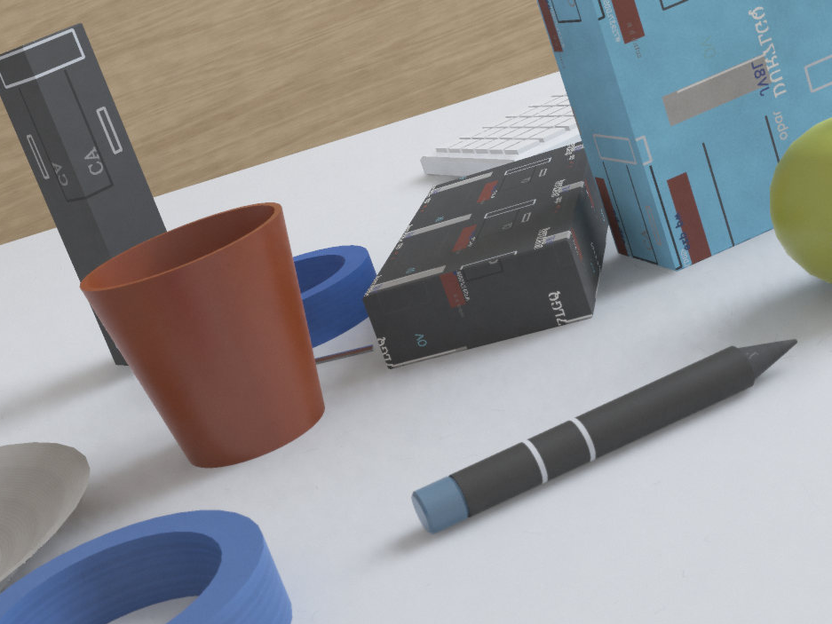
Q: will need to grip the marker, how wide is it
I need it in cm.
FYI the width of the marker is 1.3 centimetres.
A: 1.3 centimetres.
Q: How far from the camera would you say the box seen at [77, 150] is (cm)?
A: About 65.8 centimetres.
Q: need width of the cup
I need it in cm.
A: About 6.8 centimetres.
